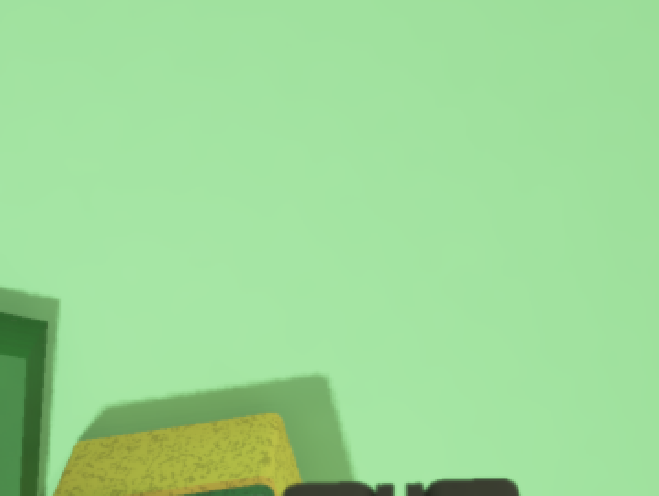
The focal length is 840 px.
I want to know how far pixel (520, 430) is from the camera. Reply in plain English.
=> Somewhere near 25.4 cm.
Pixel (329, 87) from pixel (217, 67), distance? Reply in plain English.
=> It comes to 2.7 cm.
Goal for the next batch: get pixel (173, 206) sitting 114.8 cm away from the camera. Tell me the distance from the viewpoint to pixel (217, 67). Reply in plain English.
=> It's roughly 20.3 cm from the lens.
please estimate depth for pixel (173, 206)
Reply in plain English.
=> I'd estimate 22.1 cm.
